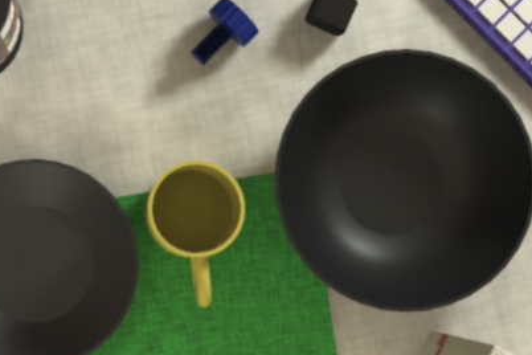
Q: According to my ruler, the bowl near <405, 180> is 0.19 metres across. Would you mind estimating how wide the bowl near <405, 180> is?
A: 0.19 metres
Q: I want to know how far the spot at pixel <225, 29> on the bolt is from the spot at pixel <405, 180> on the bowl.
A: about 0.18 metres
